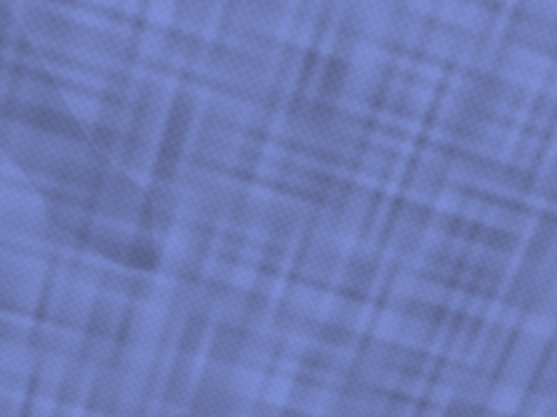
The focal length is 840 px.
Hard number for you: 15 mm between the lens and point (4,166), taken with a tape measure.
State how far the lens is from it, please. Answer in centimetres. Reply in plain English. I think there's been a mix-up: it looks like 14.7 cm, not 15 mm.
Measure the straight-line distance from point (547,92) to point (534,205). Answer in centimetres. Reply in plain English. I get 2 cm.
